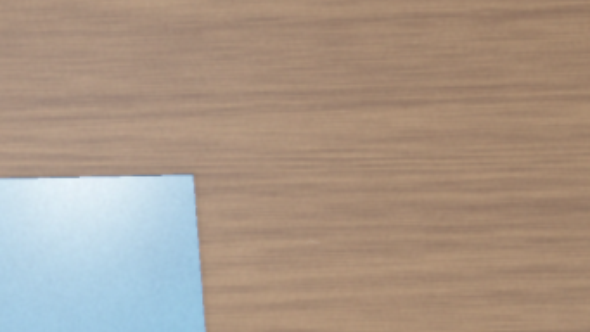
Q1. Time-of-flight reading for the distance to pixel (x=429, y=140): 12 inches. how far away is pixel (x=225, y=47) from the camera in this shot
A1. around 11.6 inches

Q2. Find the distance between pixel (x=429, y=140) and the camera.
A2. 12 inches

